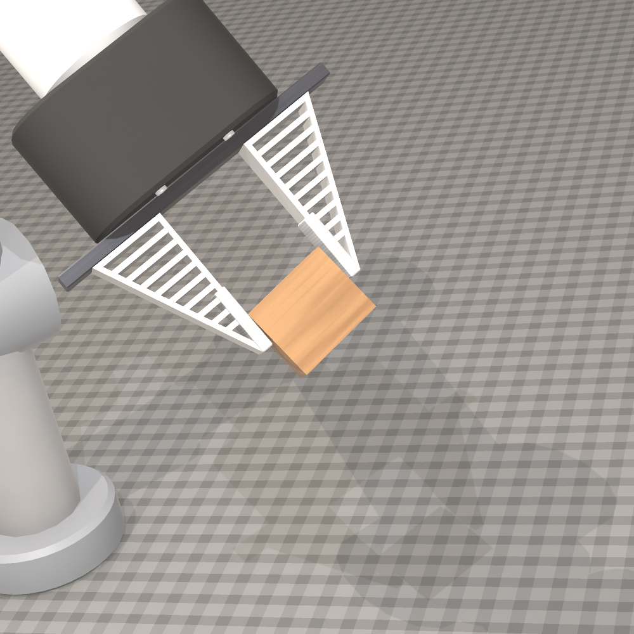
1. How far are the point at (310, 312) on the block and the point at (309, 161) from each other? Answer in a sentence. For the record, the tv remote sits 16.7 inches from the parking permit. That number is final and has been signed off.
The 3D distance between the point at (310, 312) on the block and the point at (309, 161) comes to 41.4 inches.
